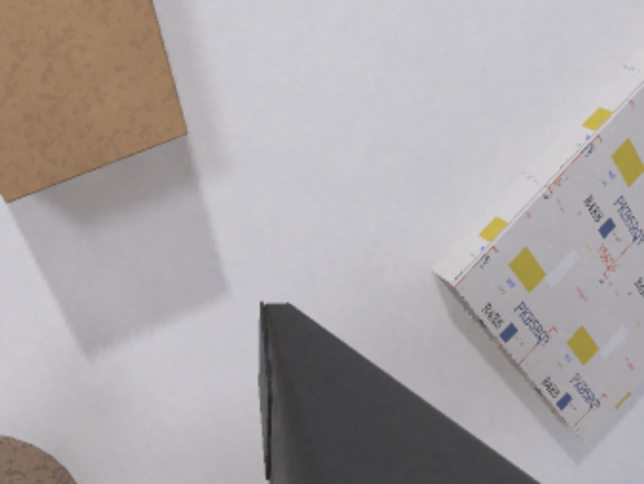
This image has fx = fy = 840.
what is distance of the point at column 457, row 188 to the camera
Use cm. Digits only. 31.6
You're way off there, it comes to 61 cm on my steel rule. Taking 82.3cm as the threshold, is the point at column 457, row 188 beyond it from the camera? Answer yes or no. no
